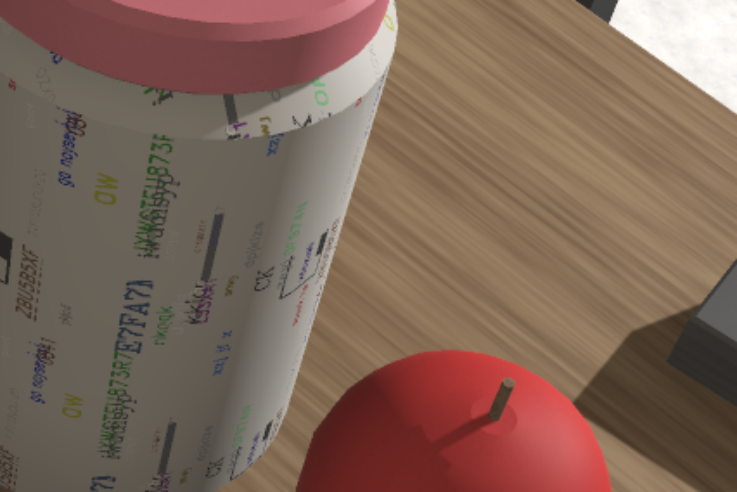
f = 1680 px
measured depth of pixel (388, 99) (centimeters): 47.7
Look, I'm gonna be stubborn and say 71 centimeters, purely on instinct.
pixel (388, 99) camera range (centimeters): 47.7
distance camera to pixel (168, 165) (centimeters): 28.2
